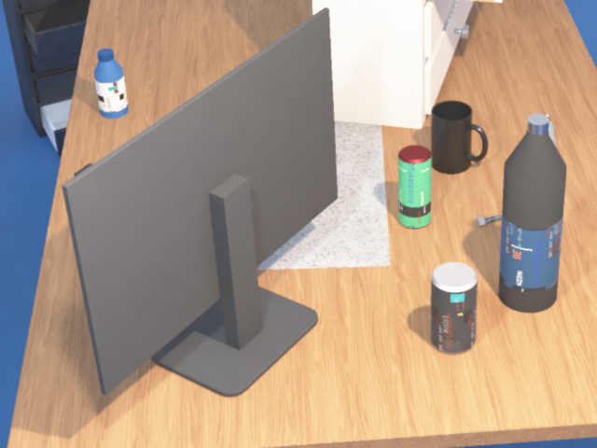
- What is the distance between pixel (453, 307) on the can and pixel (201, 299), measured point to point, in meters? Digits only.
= 0.35
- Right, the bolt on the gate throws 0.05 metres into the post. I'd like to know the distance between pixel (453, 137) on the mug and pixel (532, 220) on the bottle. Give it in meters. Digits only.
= 0.4
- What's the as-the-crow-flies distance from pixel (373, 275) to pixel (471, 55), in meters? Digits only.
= 0.73
